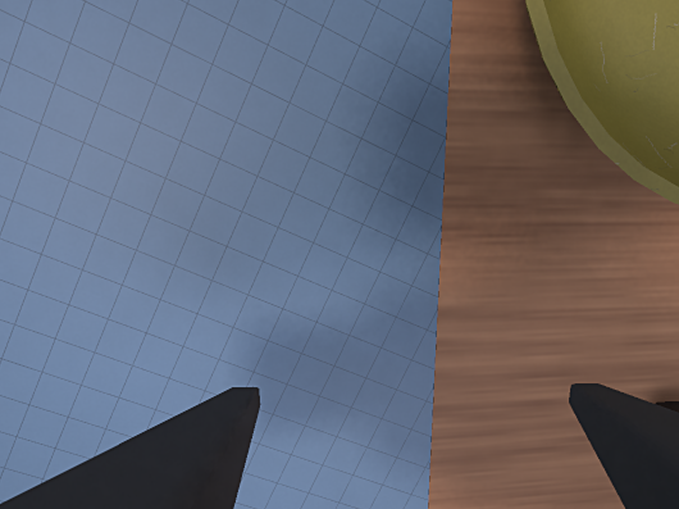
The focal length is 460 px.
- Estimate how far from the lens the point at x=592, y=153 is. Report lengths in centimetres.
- 11.2 centimeters
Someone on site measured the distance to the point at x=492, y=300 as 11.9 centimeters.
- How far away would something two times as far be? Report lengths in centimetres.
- 23.8 centimeters
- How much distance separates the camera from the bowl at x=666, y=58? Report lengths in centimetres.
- 10.4 centimeters
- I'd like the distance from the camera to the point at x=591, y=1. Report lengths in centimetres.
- 10 centimeters
